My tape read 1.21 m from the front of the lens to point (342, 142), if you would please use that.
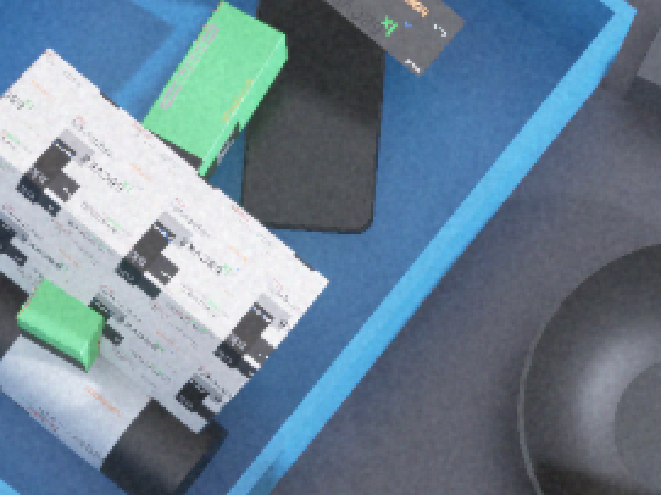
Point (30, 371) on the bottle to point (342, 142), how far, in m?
approx. 0.18 m
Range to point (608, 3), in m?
approx. 1.13 m
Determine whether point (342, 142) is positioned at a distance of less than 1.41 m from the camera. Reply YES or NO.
YES
